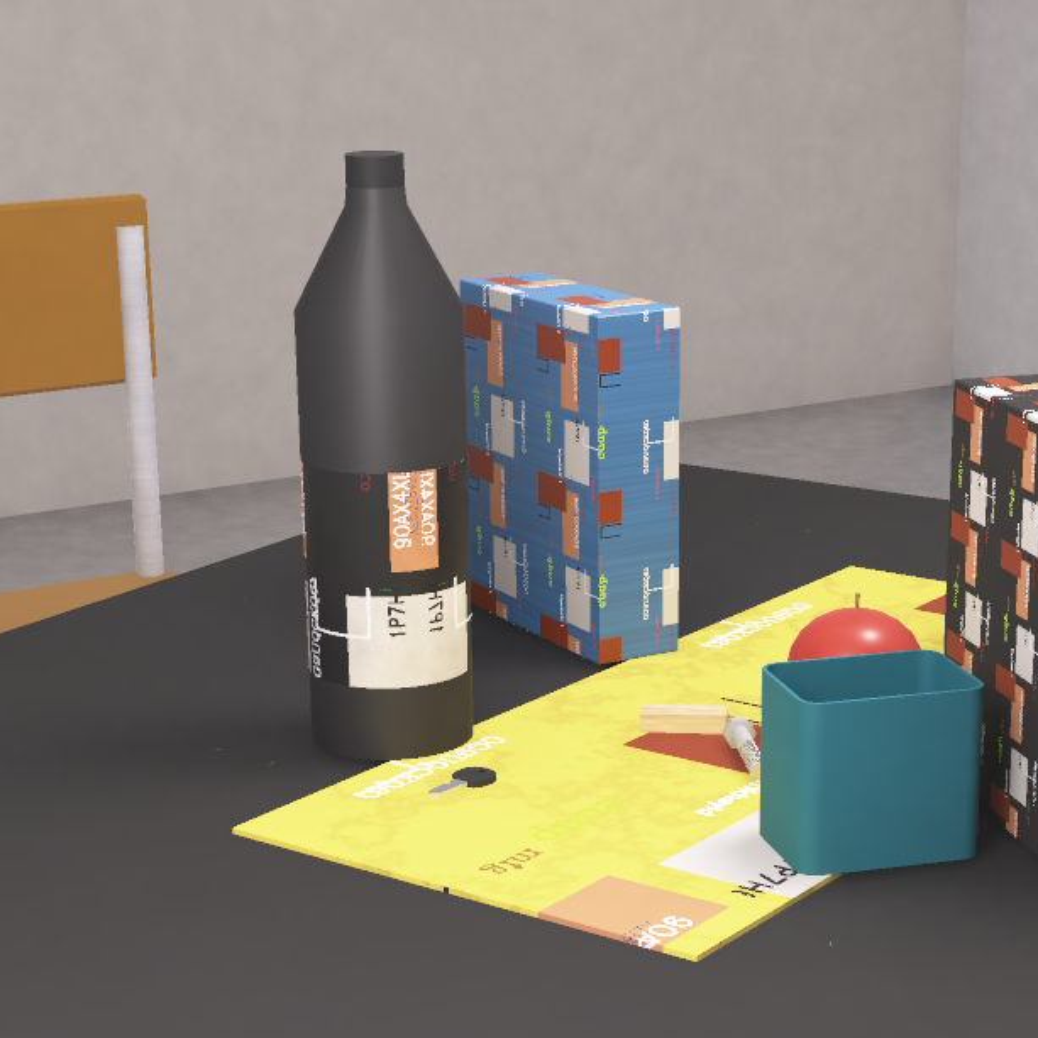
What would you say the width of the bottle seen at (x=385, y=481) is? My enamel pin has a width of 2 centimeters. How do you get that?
Depth ≈ 133.5 cm
Edge pixels: (299, 457), (465, 453)
Span in pixels = sqrt((465 - 299)^2 + (457 - 453)^2) = 166 px
Focal length ≈ 2580 px
True span = depth * span in pixels / focal length = 133.5 * 166 / 2580 = 8.6 cm
